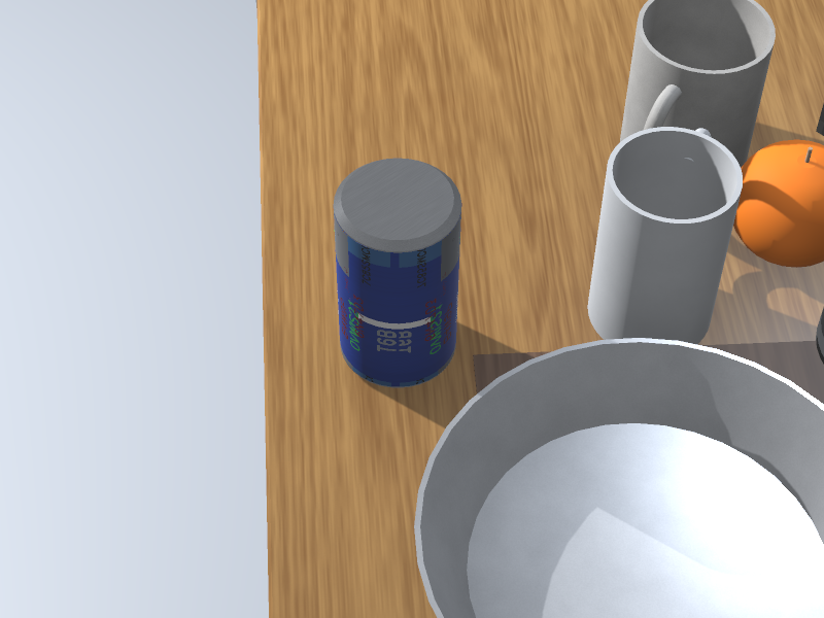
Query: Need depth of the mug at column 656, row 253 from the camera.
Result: In camera coordinates, the mug at column 656, row 253 has a depth of 32.9 inches.
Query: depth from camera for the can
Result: The distance from the camera to the can is 31.8 inches.
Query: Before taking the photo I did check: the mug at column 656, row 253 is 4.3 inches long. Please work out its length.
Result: The longest visible dimension of the mug at column 656, row 253 is 4.3 inches.
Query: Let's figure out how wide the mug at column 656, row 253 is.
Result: Width-wise, the mug at column 656, row 253 comes in at 2.5 inches.
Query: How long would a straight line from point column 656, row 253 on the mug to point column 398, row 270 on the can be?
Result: From point column 656, row 253 on the mug to point column 398, row 270 on the can it is 5.1 inches.
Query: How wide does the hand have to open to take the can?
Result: The can measures 2.3 inches across.
